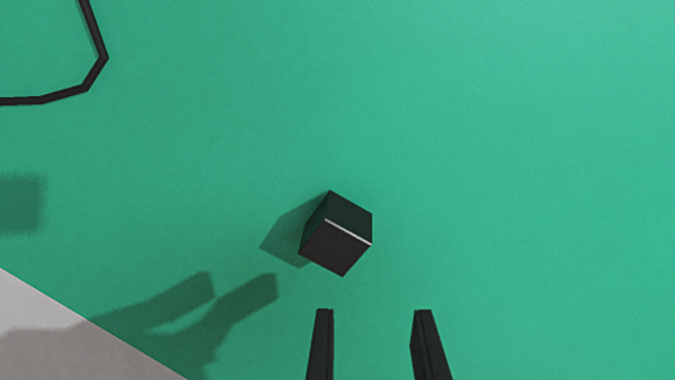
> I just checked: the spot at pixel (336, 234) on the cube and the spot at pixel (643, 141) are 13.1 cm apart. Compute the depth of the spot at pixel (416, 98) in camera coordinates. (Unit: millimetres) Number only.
163
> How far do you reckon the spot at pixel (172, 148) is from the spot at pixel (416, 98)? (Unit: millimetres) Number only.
110
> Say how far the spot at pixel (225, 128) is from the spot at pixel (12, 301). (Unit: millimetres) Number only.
195
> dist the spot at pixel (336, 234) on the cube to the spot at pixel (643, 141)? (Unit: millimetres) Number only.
131
